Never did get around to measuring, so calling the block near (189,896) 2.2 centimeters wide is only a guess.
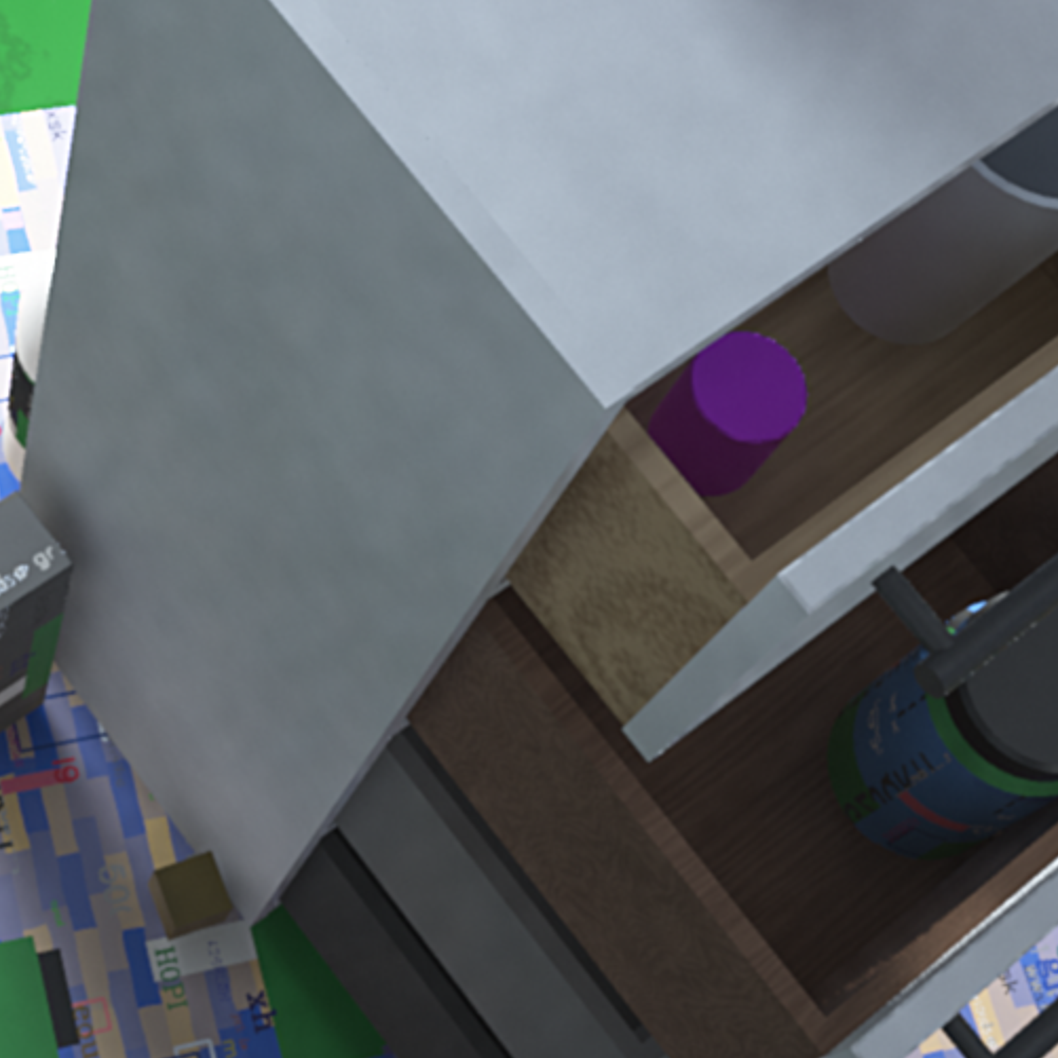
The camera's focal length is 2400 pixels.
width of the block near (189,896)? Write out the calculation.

Distance ~ 106.6 cm
Endpoints: (158, 907), (223, 883)
Size in pixels = sqrt((223 - 158)**2 + (907 - 883)**2) = 69 px
True size = distance * size in pixels / focal length = 106.6 * 69 / 2400 = 3.1 cm
